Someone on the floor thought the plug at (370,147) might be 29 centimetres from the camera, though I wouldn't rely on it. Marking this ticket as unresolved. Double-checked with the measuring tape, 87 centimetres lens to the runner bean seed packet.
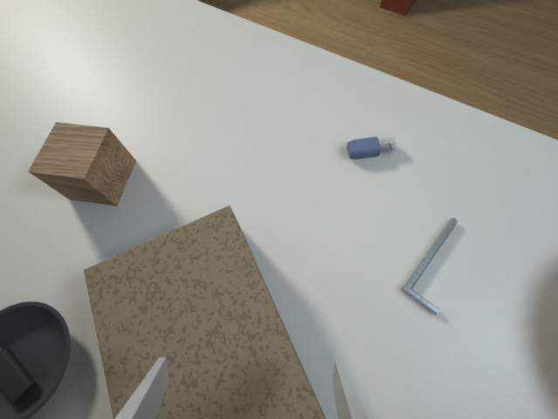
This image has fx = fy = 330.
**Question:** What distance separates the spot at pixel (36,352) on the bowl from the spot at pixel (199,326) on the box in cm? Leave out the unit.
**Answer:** 14.8

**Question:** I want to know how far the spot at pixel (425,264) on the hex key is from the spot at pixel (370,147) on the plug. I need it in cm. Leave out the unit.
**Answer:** 11.3

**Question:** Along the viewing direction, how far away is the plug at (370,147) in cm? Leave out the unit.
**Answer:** 29.8

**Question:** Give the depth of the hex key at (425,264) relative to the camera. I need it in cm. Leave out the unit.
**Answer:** 25.7

